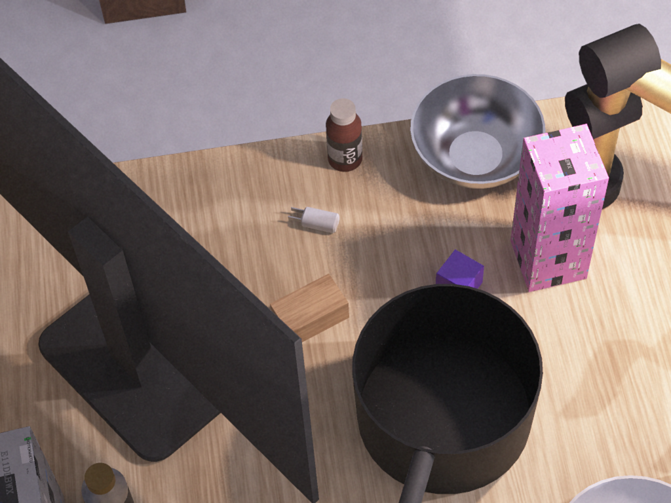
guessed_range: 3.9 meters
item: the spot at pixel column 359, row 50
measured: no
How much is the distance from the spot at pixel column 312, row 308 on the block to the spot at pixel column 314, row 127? 1.3 meters
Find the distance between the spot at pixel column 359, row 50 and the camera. 3.1 meters
